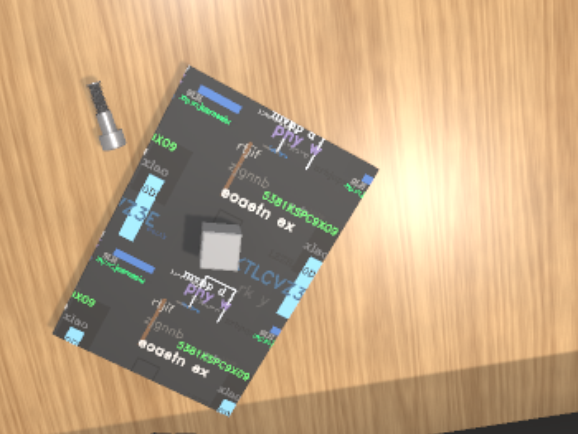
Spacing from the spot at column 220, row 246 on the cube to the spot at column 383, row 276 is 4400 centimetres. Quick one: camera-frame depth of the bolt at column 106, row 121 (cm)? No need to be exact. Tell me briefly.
About 45 centimetres from the camera.

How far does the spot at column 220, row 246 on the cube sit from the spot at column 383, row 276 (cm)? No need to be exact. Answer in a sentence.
4400 centimetres can't be right. It looks like about 15 centimetres.

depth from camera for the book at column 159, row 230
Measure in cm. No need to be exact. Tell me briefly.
Roughly 48 centimetres.

